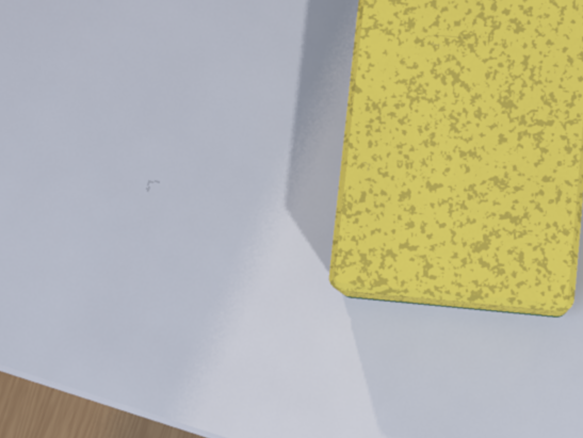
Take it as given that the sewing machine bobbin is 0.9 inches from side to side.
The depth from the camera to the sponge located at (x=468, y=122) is 14.2 inches.
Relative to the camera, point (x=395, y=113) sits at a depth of 14.4 inches.
